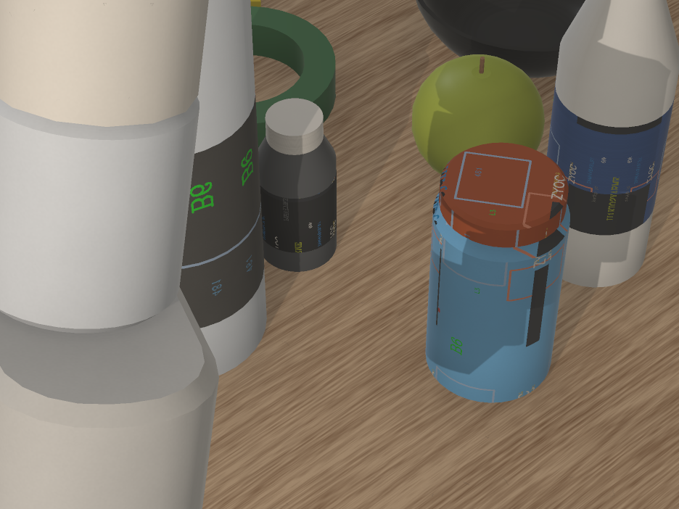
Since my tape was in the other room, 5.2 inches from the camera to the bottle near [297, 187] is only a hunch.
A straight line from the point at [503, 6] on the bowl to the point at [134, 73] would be 28.1 inches long.
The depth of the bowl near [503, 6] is 41.6 inches.
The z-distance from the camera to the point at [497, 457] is 31.8 inches.
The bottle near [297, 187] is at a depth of 33.5 inches.
